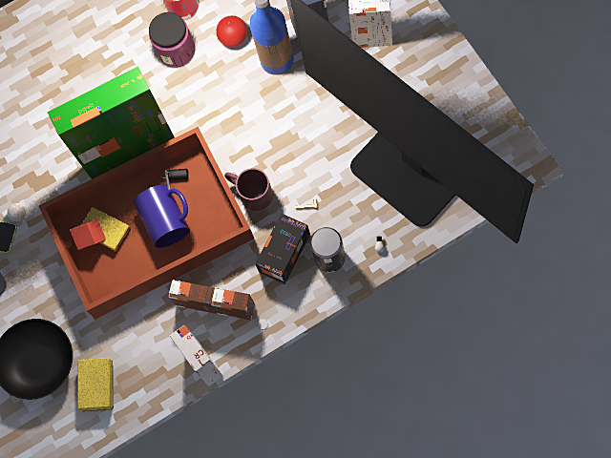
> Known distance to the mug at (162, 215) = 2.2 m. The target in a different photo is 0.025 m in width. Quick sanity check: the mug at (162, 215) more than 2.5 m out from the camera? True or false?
False
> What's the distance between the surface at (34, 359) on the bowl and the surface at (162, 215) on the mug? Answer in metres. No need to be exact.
0.3 m
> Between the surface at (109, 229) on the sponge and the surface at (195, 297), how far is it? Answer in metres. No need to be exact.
0.2 m
